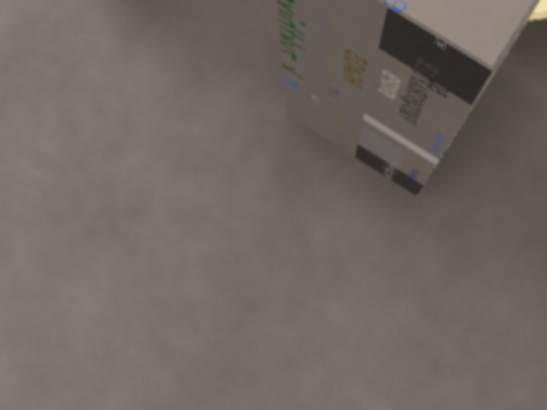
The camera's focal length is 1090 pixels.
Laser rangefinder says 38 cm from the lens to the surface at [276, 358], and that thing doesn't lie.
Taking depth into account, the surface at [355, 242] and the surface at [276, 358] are 5 cm apart.
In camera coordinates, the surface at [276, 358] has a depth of 38 cm.
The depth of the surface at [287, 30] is 29 cm.
